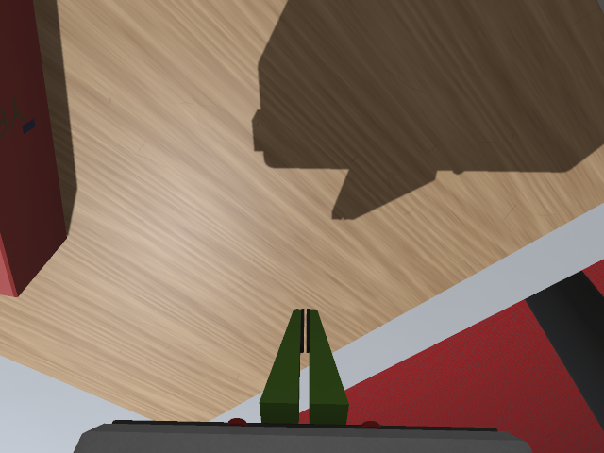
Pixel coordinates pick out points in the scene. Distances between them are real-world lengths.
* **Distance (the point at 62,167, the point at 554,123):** 182 millimetres.
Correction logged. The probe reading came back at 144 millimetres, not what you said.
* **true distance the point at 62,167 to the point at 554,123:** 144 millimetres.
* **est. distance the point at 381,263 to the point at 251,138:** 65 millimetres.
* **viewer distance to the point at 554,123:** 105 millimetres.
